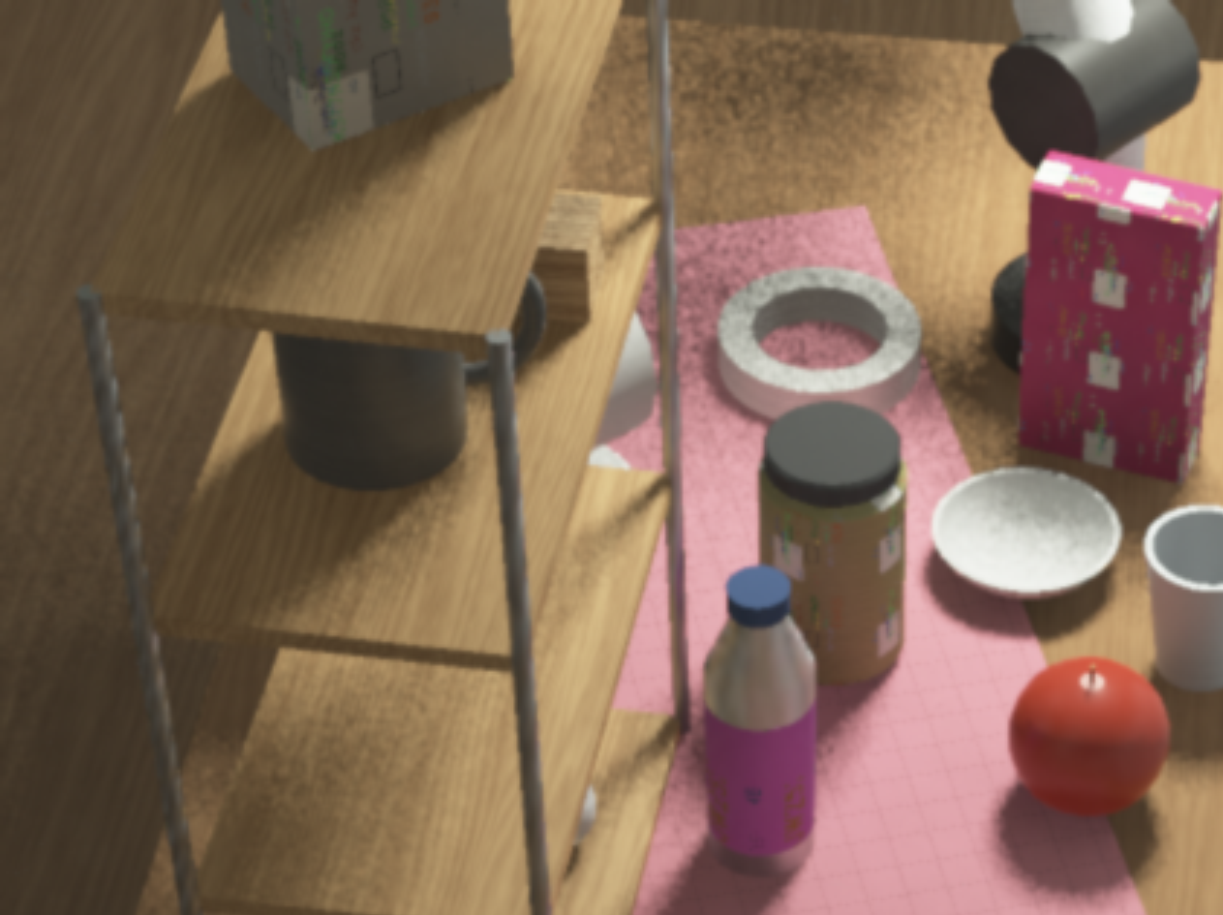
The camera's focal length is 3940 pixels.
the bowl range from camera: 2.11 metres
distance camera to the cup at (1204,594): 1.98 metres
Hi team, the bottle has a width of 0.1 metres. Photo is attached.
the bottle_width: 0.1 metres
